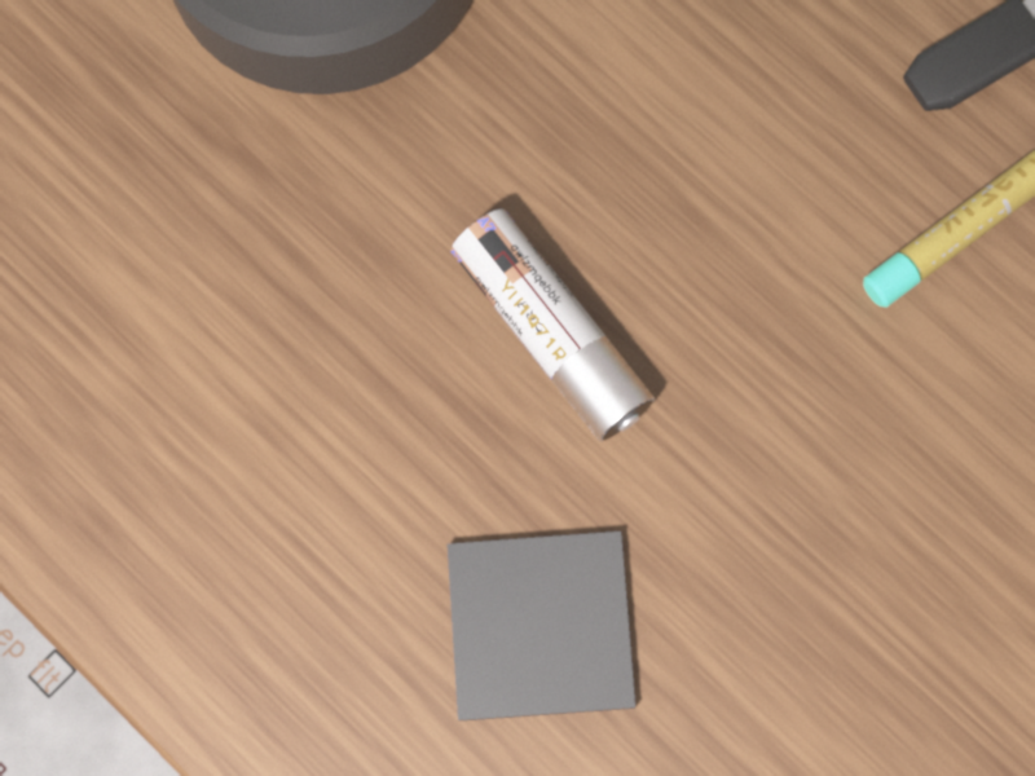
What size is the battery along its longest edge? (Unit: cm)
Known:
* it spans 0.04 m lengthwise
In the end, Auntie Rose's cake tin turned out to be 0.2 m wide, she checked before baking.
4

